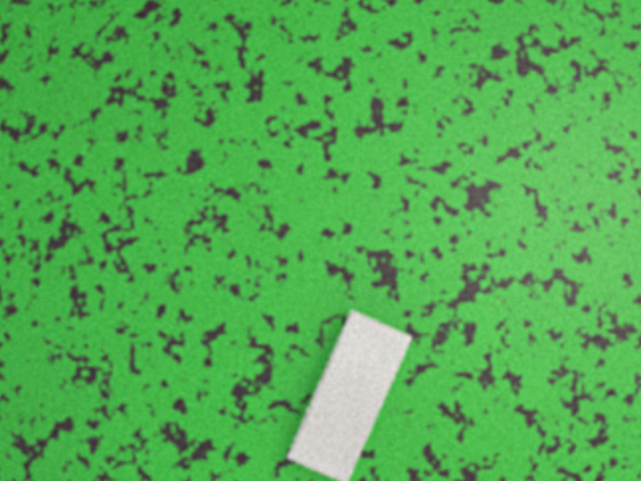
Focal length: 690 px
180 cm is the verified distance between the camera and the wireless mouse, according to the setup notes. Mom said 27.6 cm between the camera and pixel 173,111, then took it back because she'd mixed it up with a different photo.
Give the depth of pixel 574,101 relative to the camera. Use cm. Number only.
23.9
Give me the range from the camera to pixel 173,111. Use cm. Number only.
24.2
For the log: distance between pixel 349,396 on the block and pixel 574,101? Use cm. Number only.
13.4
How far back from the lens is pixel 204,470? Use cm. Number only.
22.7
